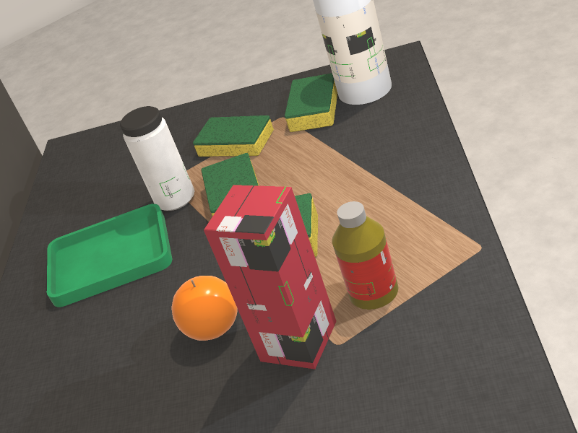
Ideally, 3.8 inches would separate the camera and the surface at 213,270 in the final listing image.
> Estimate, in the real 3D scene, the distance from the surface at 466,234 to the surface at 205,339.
13.4 inches
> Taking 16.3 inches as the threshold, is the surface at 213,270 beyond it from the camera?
yes
